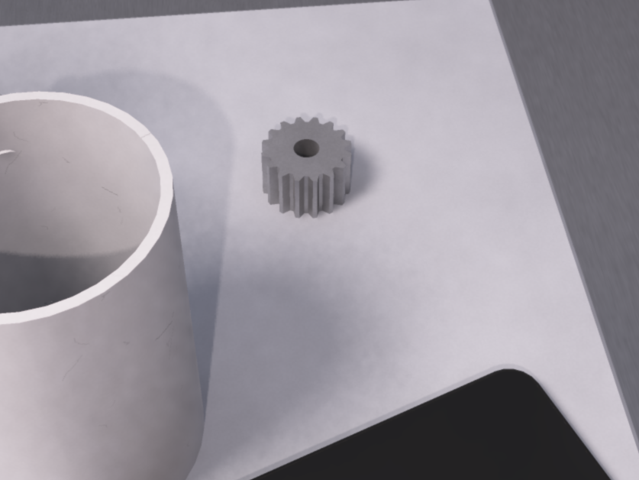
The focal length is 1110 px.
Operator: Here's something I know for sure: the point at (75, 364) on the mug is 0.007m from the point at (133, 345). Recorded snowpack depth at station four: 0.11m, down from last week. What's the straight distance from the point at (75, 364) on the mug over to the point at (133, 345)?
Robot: 0.007m
